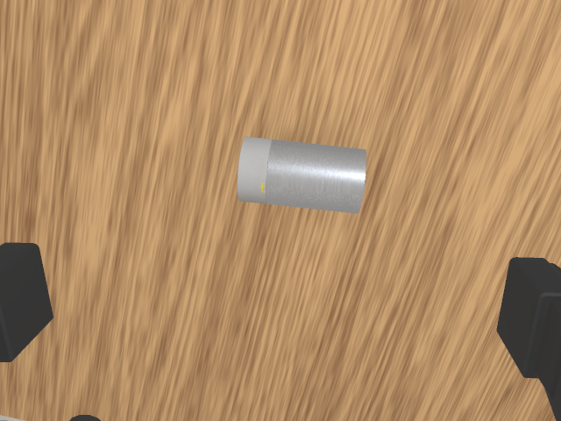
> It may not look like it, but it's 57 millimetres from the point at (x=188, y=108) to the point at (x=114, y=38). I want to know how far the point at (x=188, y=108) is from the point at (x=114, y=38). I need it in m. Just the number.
0.057
